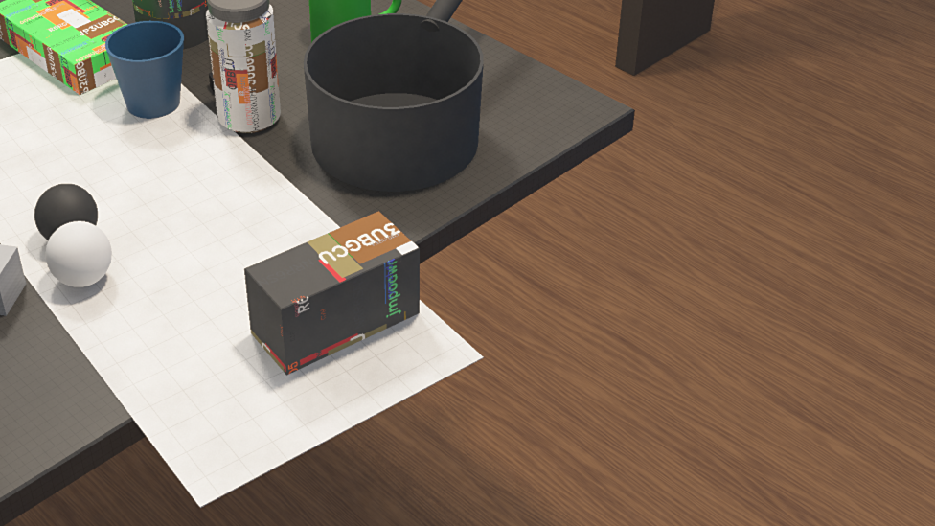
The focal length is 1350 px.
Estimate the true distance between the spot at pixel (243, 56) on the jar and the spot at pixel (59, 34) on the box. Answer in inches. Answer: 10.4 inches
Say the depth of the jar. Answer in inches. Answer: 50.9 inches
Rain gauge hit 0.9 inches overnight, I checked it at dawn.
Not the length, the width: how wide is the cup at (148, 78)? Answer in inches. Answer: 2.7 inches
